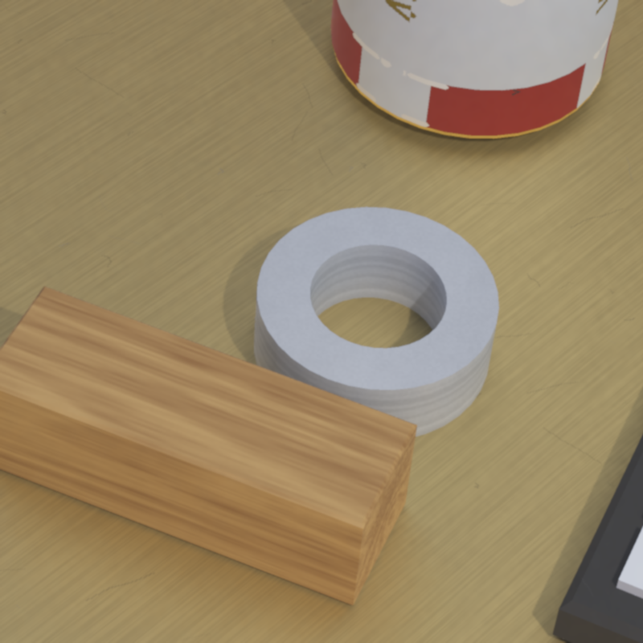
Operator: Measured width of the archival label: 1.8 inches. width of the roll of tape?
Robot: about 2.3 inches
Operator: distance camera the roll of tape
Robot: about 21.9 inches
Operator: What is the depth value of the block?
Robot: about 19.4 inches
